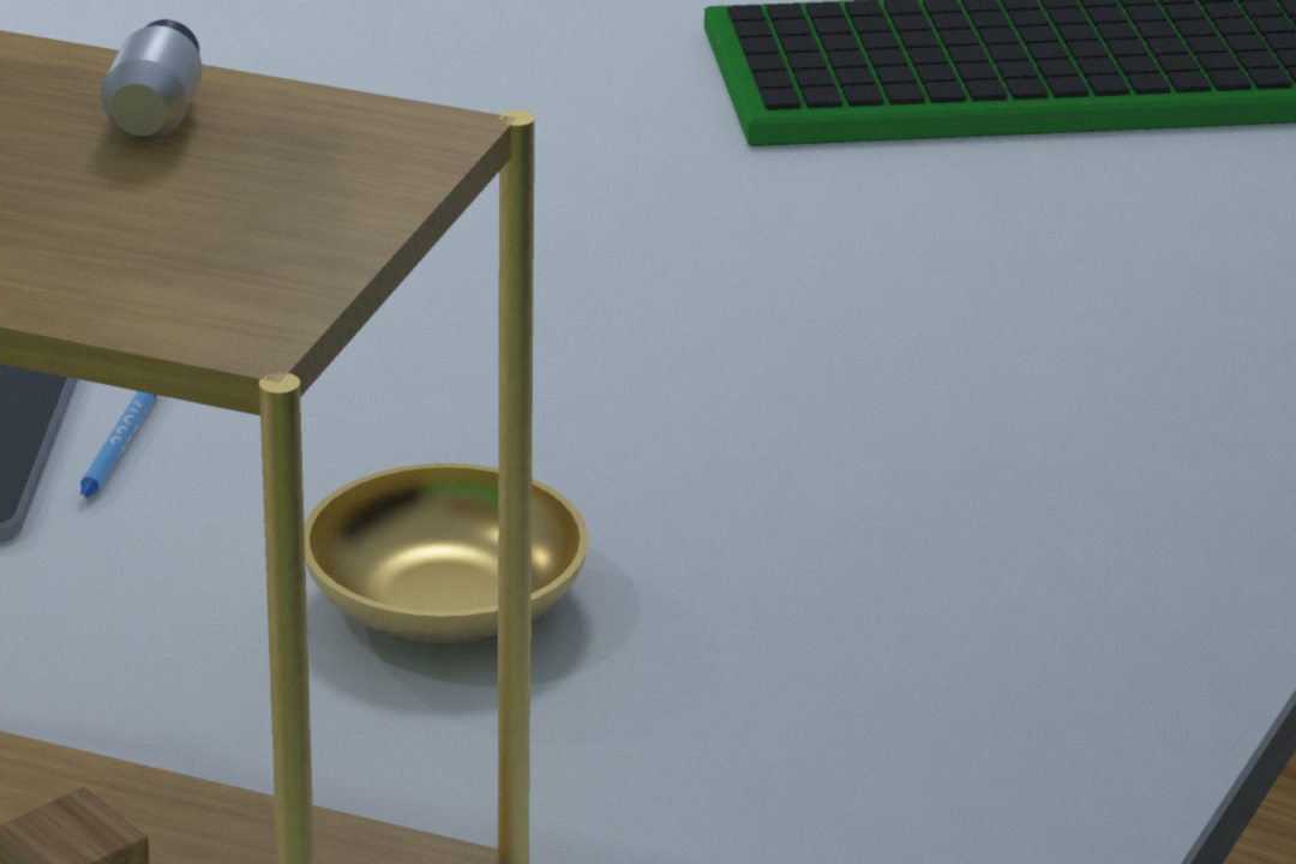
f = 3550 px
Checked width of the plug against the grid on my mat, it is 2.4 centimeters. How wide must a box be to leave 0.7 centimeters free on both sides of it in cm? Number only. 3.8
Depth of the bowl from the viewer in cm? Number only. 132.1
